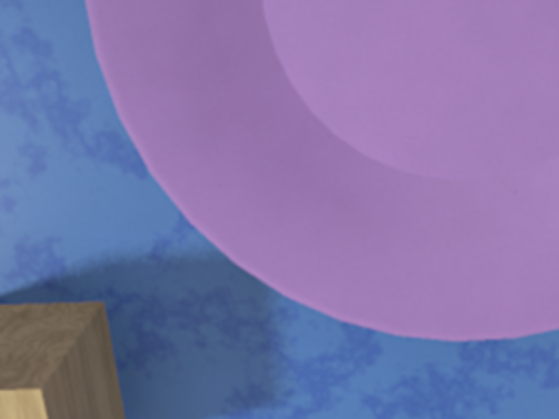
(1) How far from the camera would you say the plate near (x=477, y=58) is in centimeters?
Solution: 26 cm
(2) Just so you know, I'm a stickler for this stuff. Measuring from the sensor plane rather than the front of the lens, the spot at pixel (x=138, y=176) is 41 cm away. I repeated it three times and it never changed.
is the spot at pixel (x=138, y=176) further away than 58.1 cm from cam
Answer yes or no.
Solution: No
